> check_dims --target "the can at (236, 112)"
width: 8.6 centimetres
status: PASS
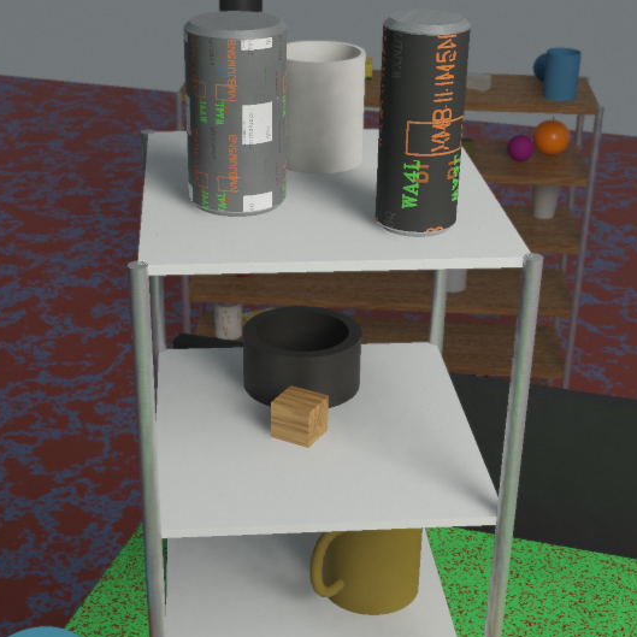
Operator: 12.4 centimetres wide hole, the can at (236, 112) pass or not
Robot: Yes.
